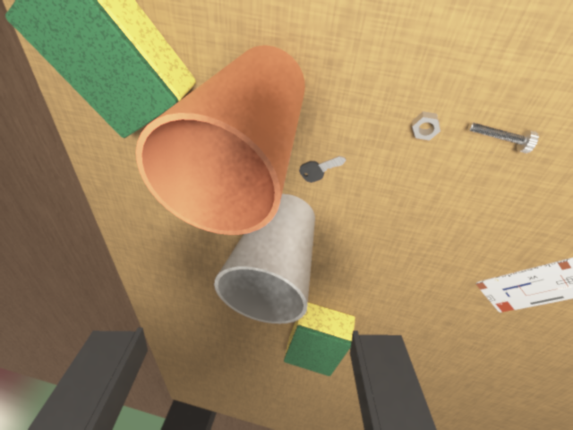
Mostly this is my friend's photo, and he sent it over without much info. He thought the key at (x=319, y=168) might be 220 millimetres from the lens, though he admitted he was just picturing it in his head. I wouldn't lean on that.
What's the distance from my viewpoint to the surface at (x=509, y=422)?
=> ~534 millimetres
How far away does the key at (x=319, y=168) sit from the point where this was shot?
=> ~295 millimetres
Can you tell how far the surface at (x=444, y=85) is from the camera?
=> ~230 millimetres
